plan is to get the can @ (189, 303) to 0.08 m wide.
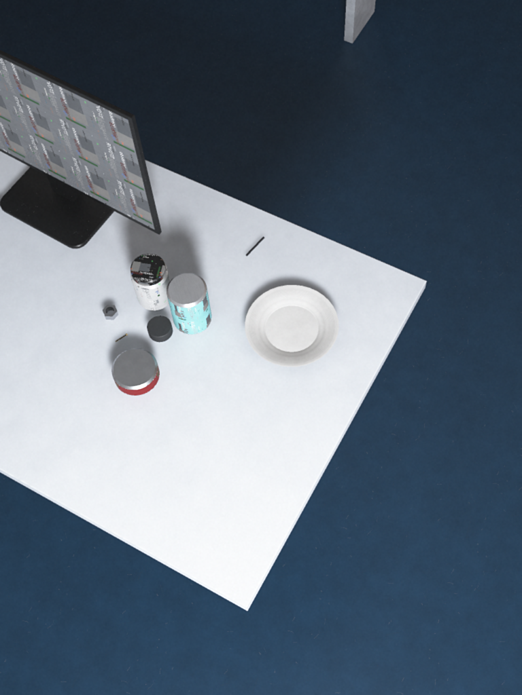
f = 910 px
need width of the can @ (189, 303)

0.07 m wide.

